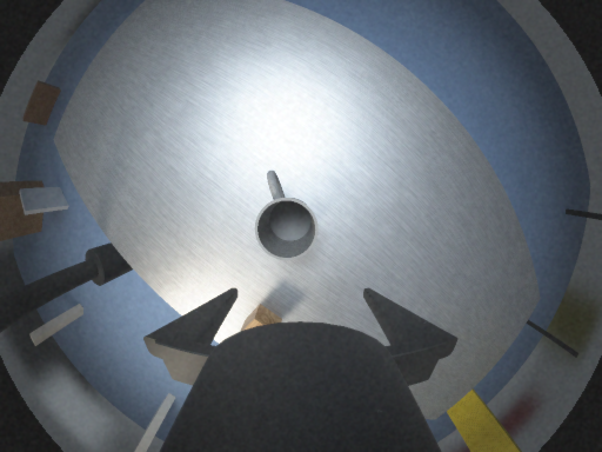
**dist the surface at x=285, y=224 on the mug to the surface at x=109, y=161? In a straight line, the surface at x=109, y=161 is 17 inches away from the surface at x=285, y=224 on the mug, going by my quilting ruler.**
17 inches.

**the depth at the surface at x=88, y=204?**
12.3 inches.

